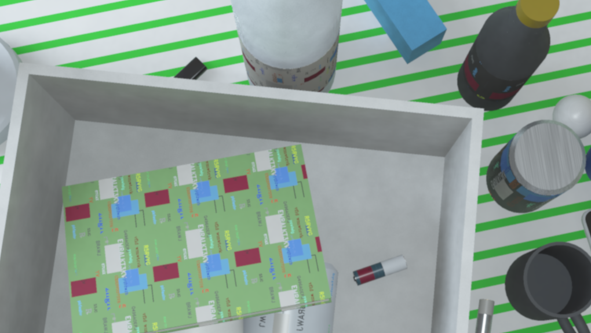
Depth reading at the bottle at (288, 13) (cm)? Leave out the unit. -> 74.2
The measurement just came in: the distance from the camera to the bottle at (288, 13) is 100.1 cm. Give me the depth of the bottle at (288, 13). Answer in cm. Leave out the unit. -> 100.1
